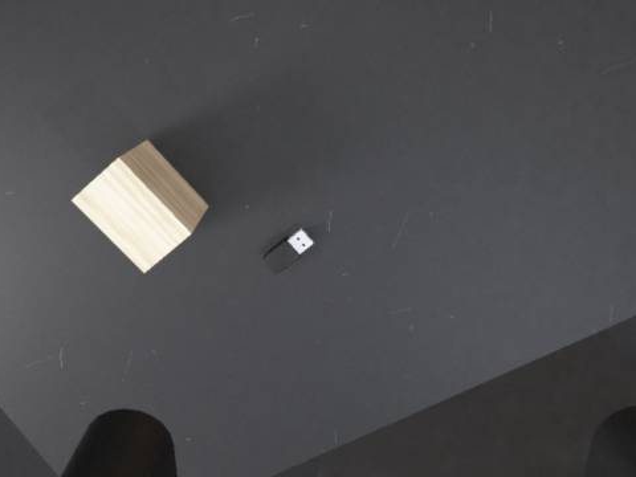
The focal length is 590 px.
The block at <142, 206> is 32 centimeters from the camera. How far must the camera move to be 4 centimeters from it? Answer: 28 centimeters
